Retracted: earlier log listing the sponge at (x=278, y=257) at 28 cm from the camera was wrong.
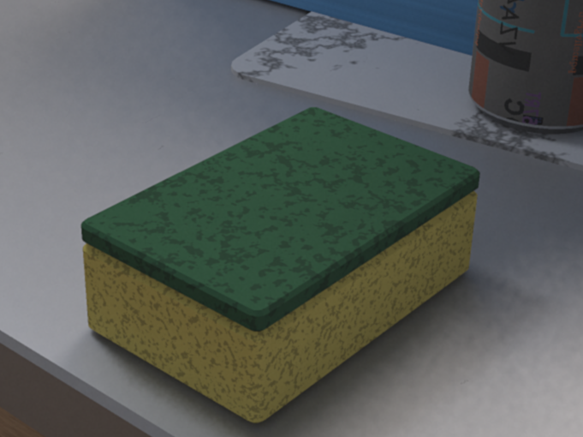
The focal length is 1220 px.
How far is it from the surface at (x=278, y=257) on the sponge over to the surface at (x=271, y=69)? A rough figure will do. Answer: roughly 19 cm
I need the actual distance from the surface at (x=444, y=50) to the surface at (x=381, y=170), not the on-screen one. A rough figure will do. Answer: roughly 17 cm
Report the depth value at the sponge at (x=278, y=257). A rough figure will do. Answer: roughly 30 cm
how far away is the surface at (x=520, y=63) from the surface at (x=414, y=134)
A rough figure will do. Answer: roughly 4 cm
